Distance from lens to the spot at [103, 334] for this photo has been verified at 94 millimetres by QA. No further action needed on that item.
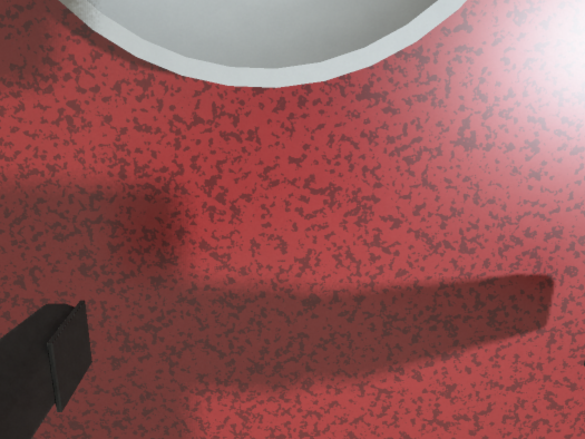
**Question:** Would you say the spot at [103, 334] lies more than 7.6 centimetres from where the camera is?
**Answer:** Yes

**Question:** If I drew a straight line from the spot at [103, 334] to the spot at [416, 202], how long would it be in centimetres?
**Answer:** Straight line: 5.7 centimetres.

